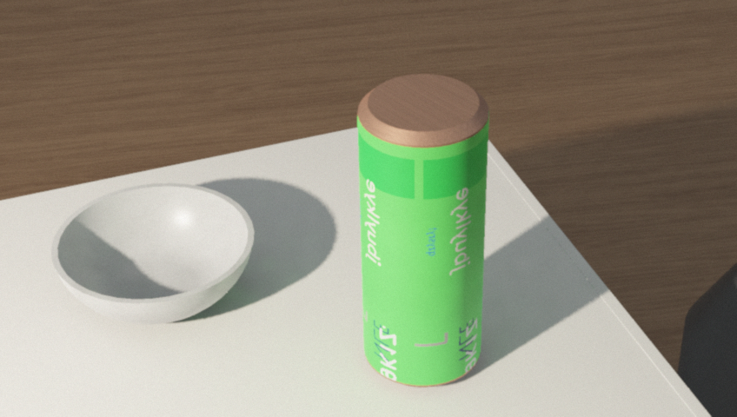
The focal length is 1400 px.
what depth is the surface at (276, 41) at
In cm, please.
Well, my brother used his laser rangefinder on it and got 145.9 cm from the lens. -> 145.9 cm, as you mentioned.
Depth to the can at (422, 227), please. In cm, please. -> That's 52.9 cm.
